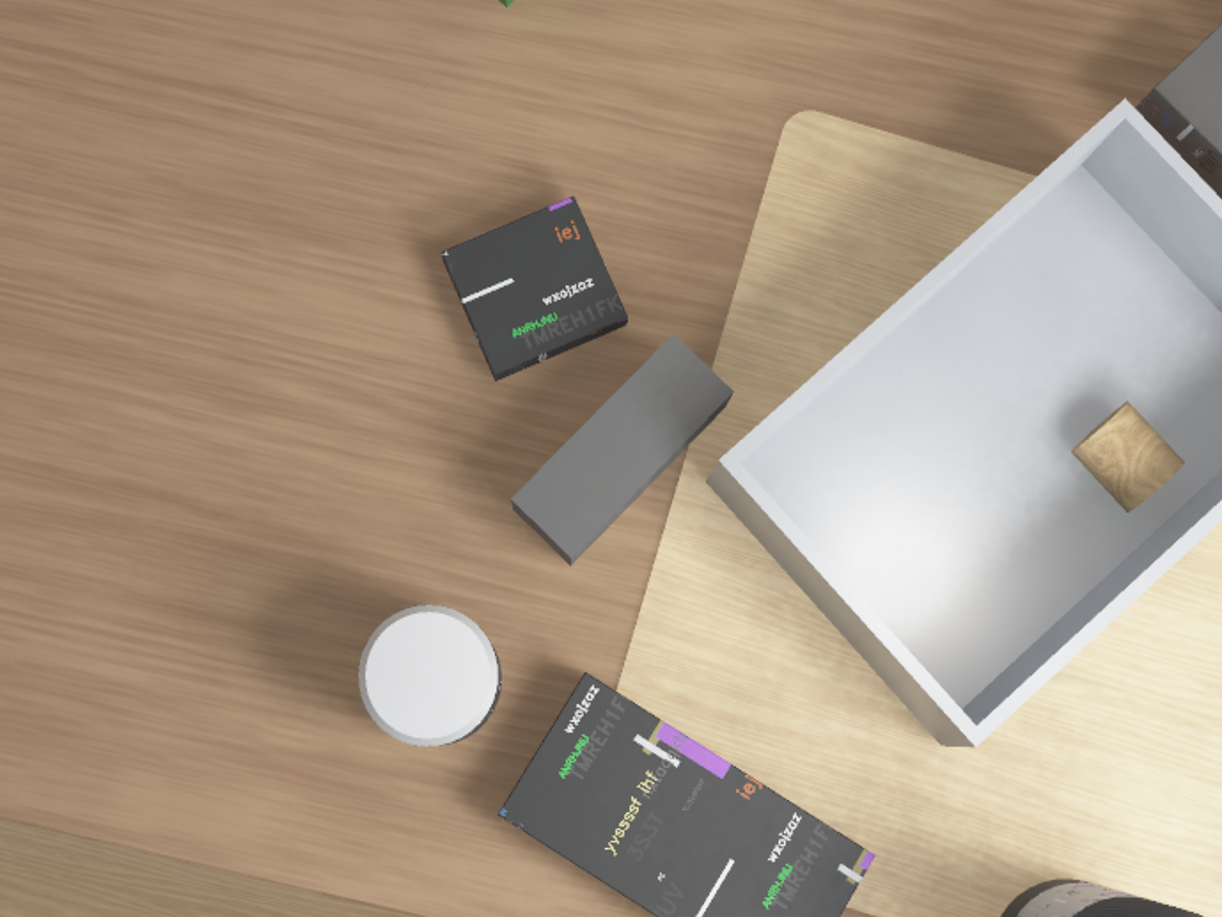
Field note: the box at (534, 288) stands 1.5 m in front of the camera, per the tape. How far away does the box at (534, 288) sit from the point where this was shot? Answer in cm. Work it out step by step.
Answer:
Depth = 150.0 cm, as given
There's nothing to calculate: the depth is 150.0 cm.
